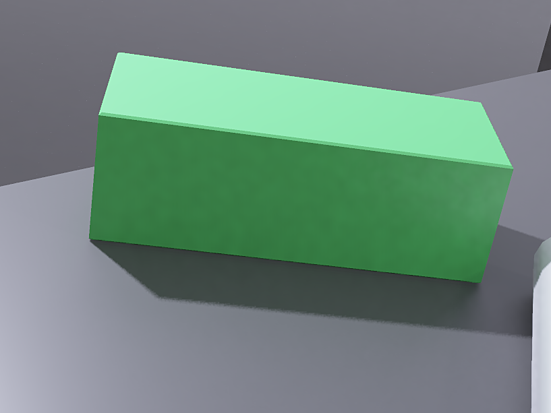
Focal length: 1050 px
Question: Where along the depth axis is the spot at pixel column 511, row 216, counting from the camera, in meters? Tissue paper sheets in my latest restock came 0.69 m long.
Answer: 0.428

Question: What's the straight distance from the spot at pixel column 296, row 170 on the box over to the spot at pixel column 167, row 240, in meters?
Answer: 0.051

